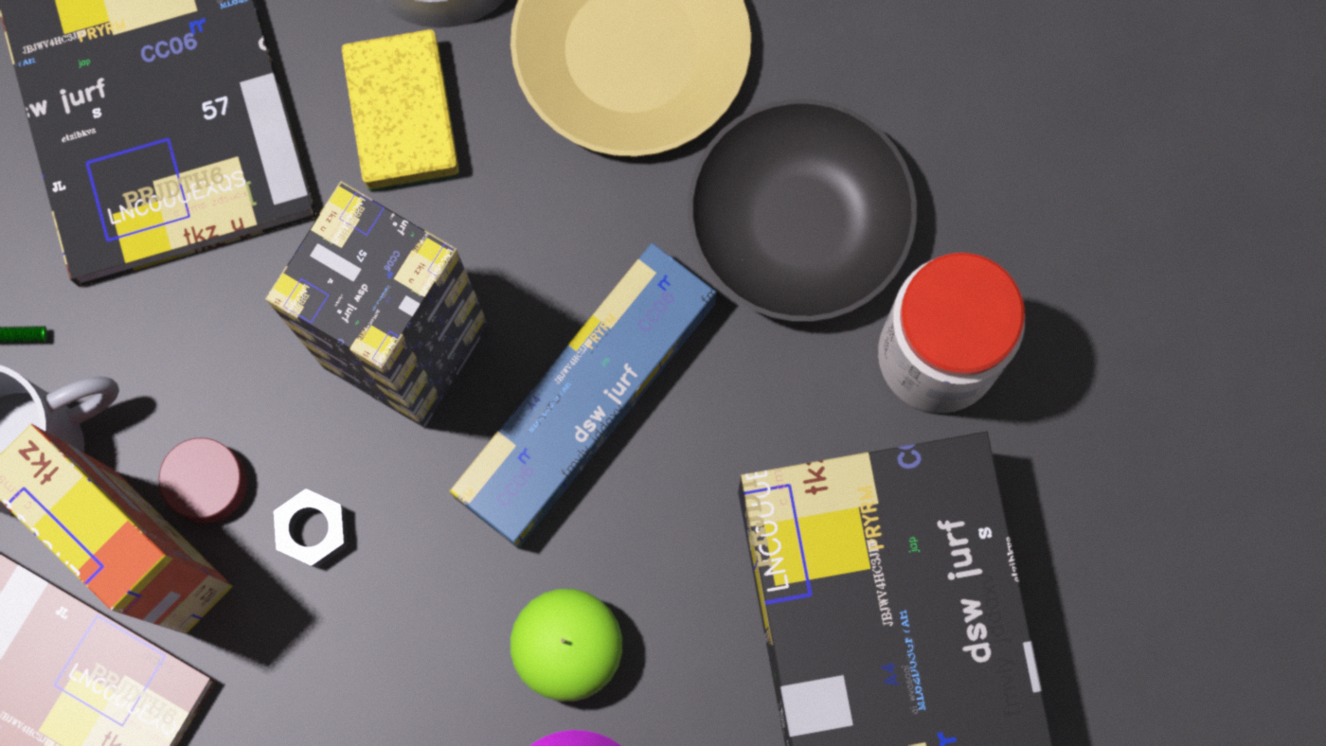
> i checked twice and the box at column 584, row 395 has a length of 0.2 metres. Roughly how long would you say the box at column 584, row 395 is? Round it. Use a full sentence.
Along its longest axis, the box at column 584, row 395 measures 0.2 metres.
